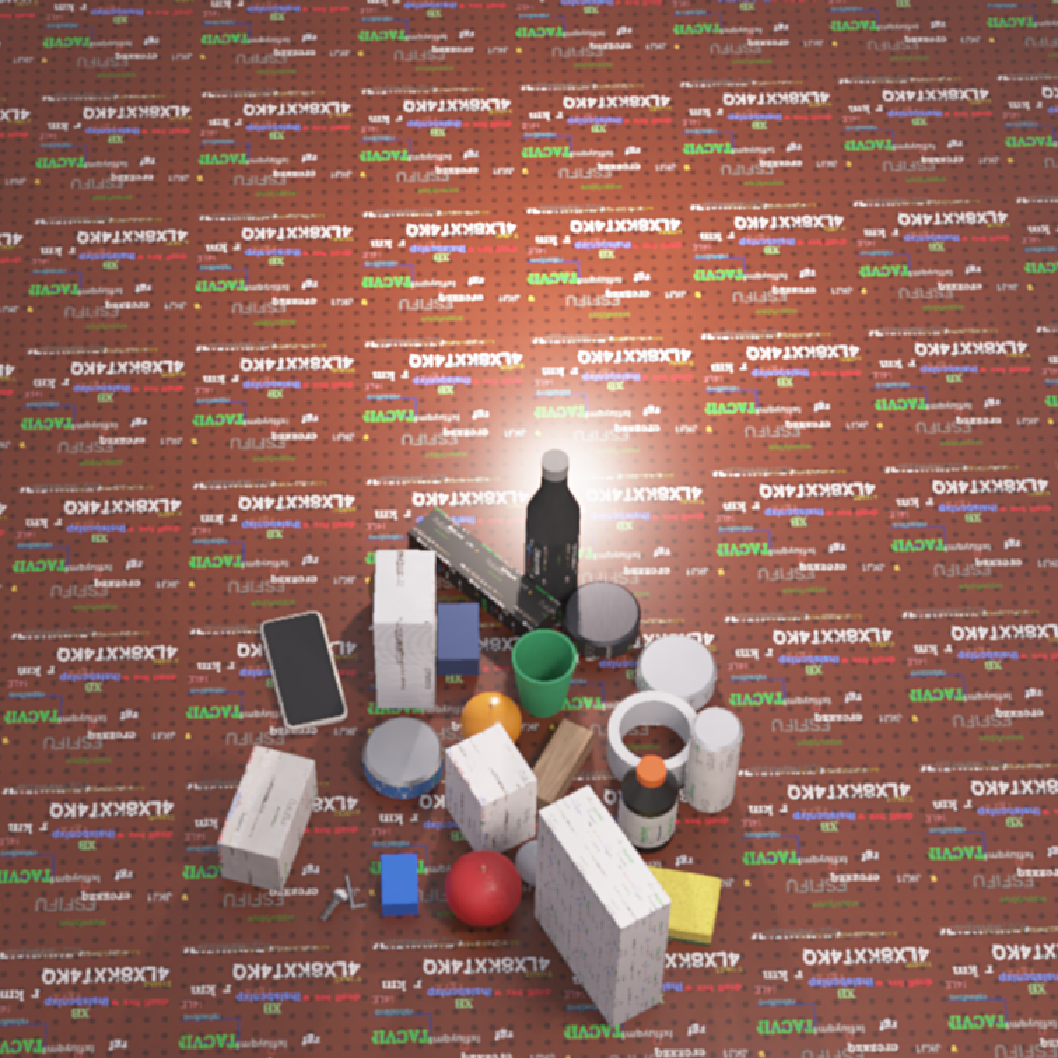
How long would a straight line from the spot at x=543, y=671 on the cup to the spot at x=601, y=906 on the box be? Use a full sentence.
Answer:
The vector from the spot at x=543, y=671 on the cup to the spot at x=601, y=906 on the box has a length of 0.4m.
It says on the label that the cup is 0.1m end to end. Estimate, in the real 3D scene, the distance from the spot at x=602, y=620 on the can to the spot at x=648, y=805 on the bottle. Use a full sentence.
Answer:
The Euclidean distance from the spot at x=602, y=620 on the can to the spot at x=648, y=805 on the bottle measures 0.3m.
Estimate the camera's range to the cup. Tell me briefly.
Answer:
In camera coordinates, the cup has a depth of 3.7m.
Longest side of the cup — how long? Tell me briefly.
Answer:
The overall length of the cup works out to 0.1m.
